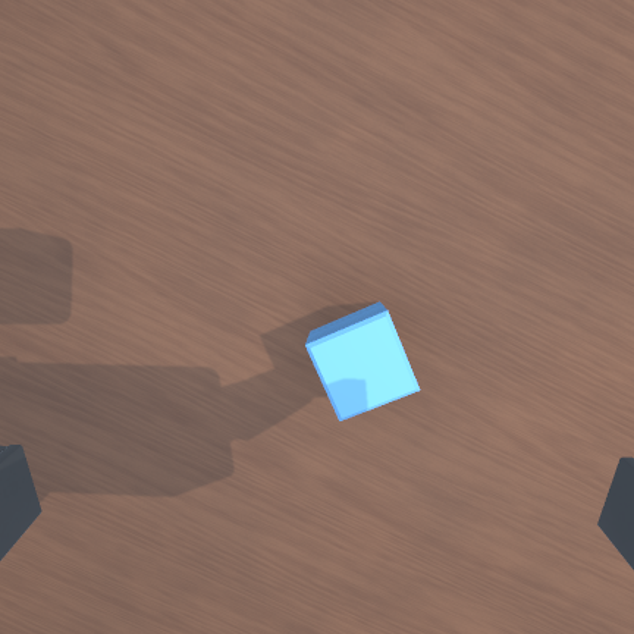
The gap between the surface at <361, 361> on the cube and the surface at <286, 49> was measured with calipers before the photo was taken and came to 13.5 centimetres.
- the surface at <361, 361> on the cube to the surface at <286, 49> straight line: 13.5 centimetres
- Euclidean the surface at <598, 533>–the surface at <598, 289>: 12.5 centimetres
